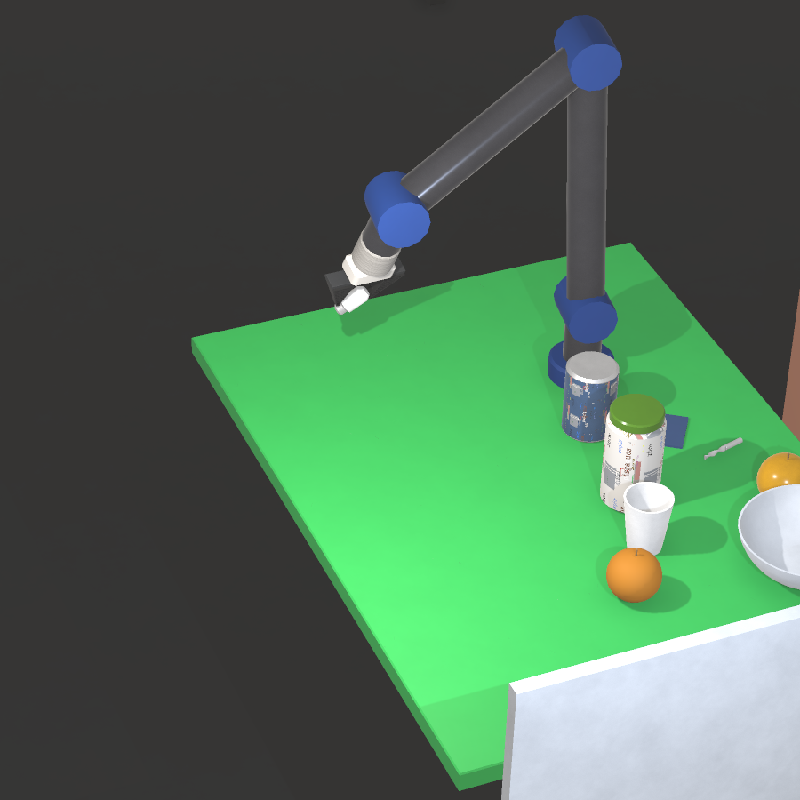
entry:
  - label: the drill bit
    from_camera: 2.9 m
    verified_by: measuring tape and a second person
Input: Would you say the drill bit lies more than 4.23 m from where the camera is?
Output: Nope.
